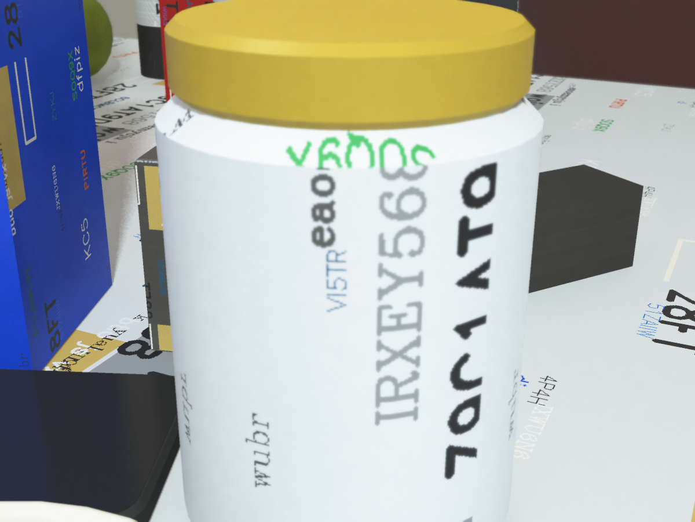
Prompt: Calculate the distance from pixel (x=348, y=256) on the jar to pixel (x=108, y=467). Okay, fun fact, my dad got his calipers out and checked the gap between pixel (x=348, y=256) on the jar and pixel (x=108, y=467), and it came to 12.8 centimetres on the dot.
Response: 12.8 centimetres

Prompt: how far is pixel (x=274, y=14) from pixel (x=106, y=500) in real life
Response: 14.6 centimetres

